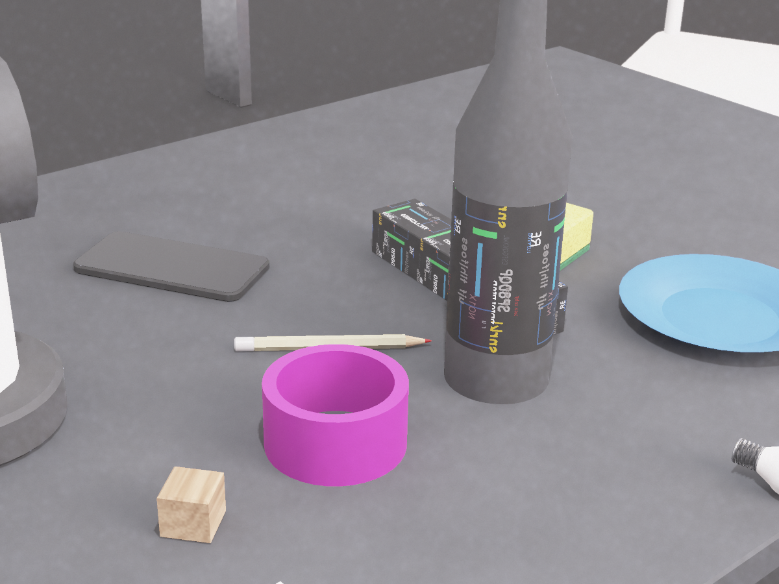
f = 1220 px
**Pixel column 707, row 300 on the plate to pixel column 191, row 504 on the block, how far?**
approximately 479mm

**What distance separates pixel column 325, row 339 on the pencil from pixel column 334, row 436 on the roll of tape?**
approximately 168mm

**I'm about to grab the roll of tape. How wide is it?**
approximately 91mm

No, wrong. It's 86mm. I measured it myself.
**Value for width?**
86mm

